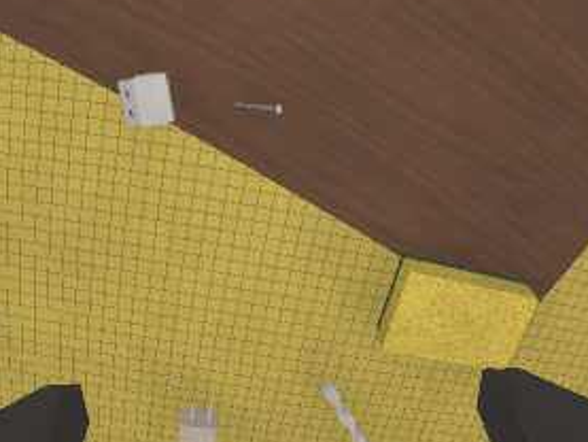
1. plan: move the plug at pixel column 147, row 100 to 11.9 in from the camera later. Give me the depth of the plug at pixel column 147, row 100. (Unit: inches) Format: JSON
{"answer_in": 14.8}
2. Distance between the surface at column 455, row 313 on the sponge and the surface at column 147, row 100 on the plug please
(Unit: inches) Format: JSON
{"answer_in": 9.2}
